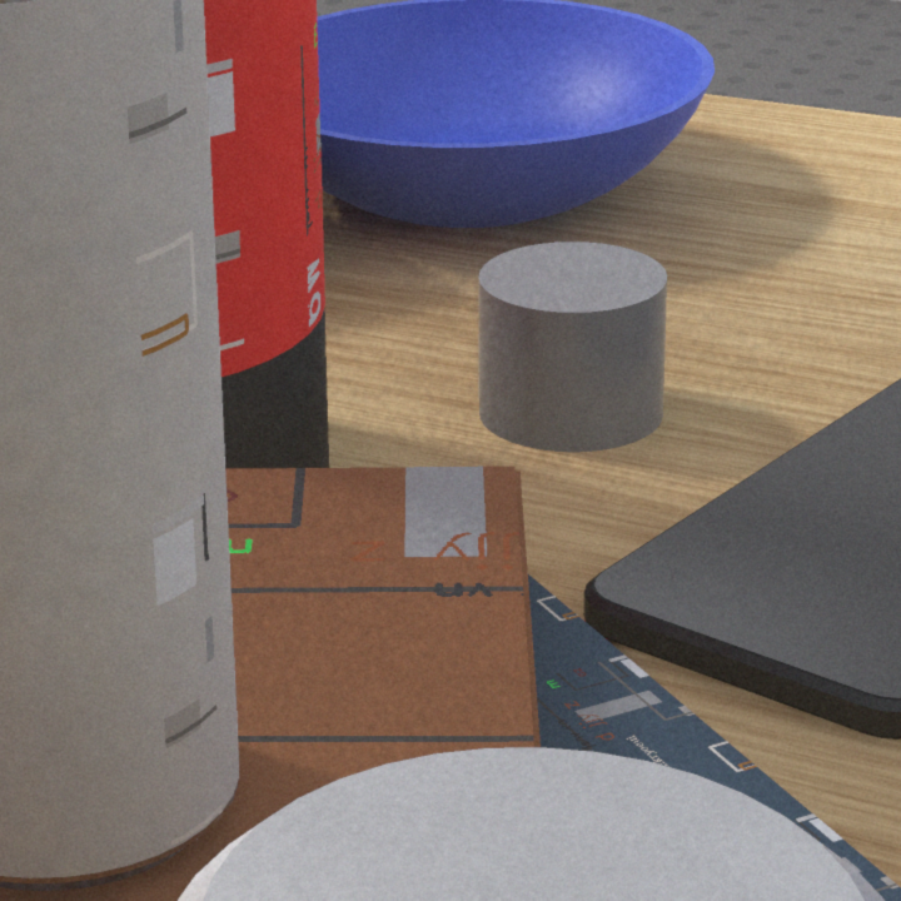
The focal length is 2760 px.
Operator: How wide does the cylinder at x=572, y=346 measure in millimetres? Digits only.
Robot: 40
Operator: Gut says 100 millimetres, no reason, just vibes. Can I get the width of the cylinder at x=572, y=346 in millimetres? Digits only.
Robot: 40
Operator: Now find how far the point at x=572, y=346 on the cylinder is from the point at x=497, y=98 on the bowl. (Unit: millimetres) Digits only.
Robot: 208
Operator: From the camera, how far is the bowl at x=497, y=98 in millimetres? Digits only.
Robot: 781
